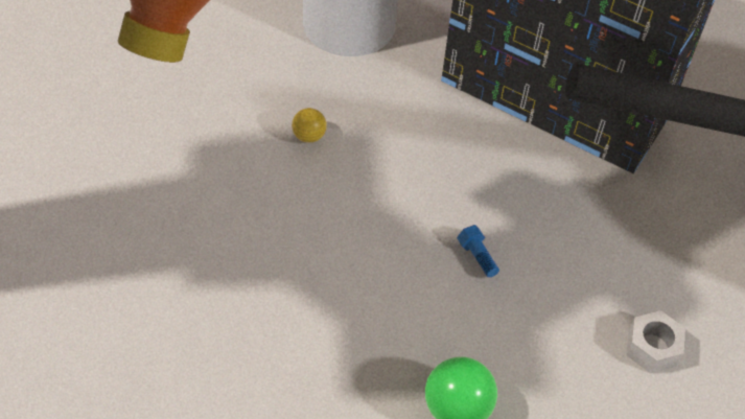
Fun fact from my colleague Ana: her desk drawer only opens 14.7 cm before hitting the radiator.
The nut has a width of 3.6 cm.
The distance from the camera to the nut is 71.4 cm.
